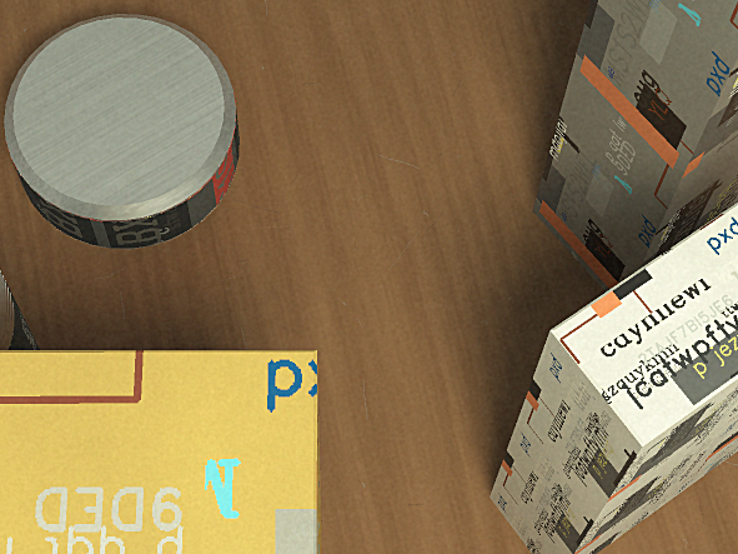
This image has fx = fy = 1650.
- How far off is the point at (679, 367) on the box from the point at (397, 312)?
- About 20.4 cm.
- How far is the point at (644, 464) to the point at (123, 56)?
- About 26.6 cm.
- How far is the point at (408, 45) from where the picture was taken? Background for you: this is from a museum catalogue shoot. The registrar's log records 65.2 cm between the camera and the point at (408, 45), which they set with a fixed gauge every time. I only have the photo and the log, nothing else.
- 65.2 cm.
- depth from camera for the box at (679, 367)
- About 41.9 cm.
